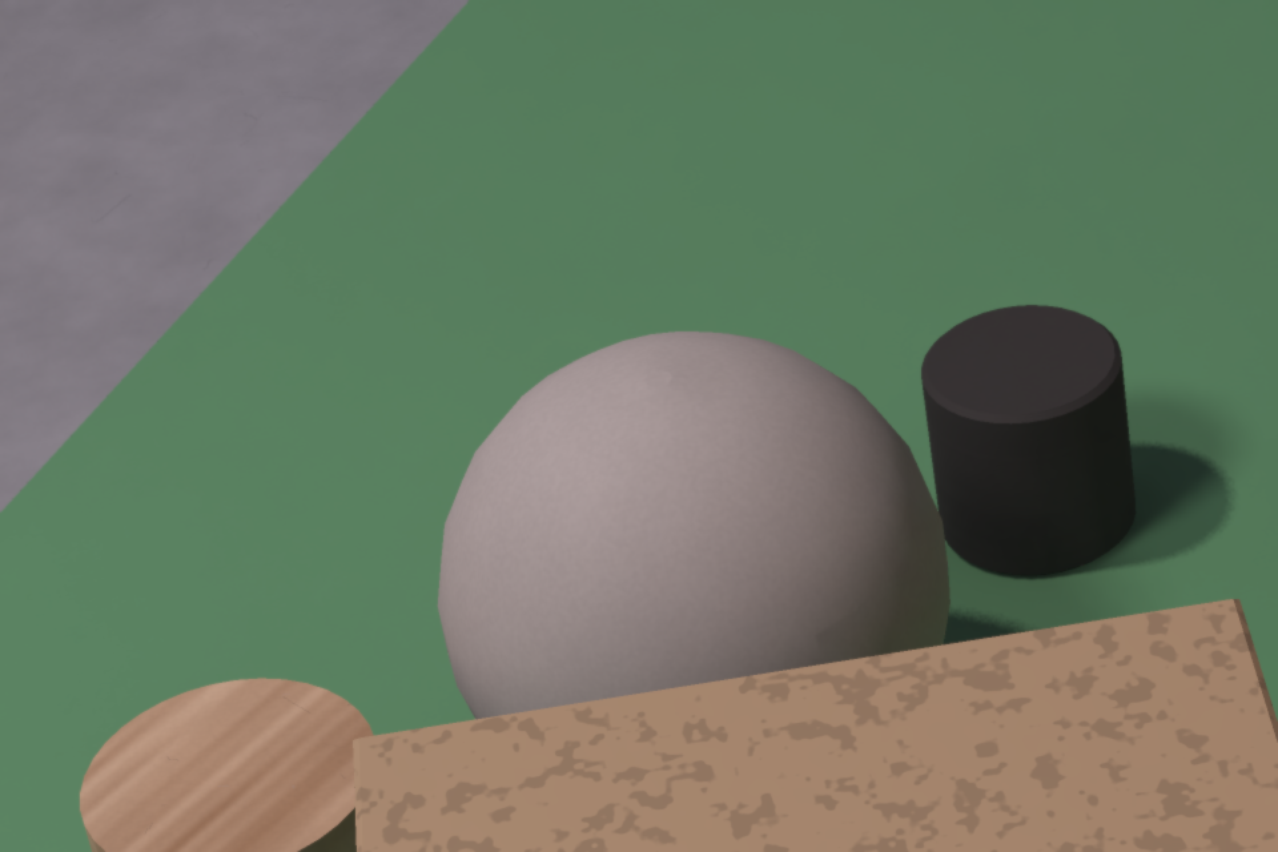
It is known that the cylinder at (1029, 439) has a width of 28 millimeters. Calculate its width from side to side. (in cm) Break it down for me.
Physical span ~ 2.8 cm (as stated)
Answer: 2.8 cm
